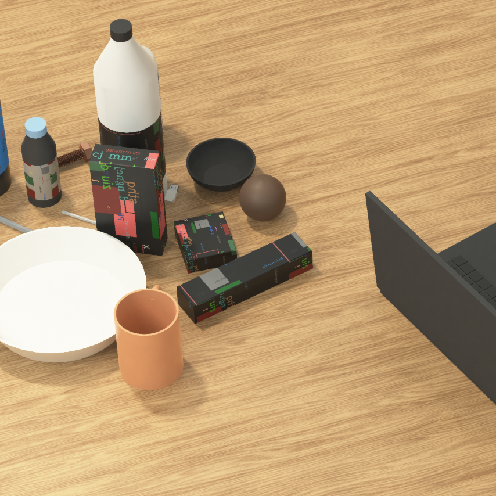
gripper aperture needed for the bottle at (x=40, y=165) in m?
0.05 m
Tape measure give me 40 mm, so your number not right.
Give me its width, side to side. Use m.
0.04 m
